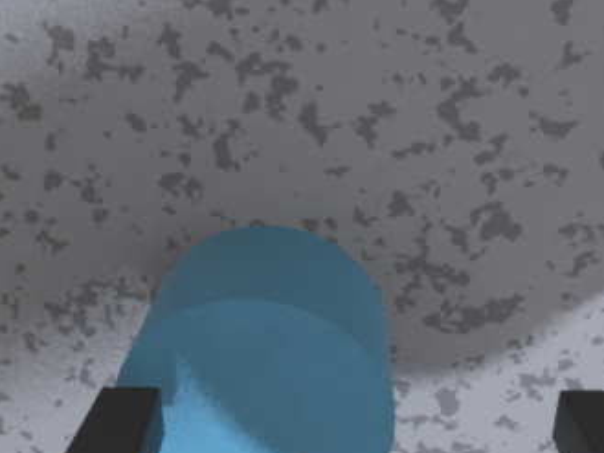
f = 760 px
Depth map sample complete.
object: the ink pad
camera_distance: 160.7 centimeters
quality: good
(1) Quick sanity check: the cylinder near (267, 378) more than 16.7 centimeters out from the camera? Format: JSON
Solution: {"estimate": false}
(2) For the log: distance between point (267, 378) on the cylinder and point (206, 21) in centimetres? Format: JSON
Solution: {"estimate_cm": 6}
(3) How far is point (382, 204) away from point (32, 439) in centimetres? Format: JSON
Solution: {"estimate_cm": 9.5}
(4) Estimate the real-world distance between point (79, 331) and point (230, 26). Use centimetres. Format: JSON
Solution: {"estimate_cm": 6.9}
